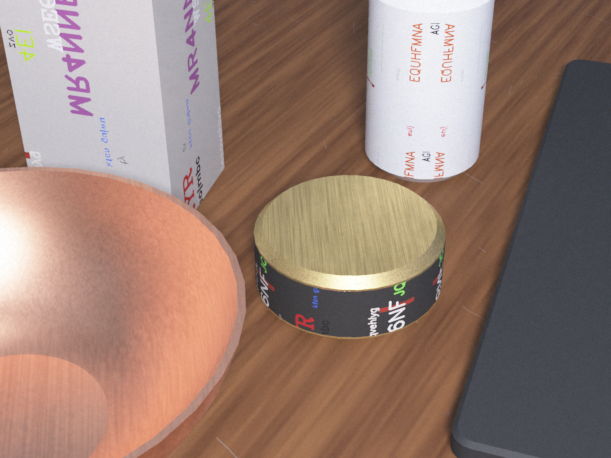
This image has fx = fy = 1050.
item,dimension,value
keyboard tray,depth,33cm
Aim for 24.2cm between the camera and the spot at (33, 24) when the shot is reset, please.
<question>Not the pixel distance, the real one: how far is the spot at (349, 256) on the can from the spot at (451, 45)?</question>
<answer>approx 12.6cm</answer>
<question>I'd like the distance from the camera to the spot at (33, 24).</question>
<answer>Its depth is about 46.4cm.</answer>
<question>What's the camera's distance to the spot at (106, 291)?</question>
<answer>Close to 44.8cm.</answer>
